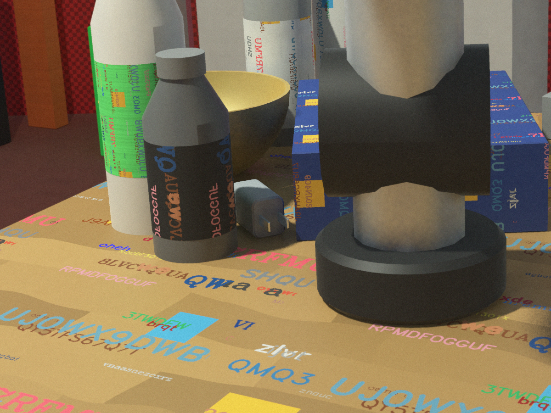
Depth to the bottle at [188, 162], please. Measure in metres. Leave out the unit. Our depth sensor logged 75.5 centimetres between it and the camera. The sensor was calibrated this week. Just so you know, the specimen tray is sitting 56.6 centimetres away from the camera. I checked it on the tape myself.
0.755
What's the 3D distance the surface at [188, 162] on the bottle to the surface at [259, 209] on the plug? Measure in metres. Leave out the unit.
0.07
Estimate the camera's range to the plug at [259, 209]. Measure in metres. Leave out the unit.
0.803
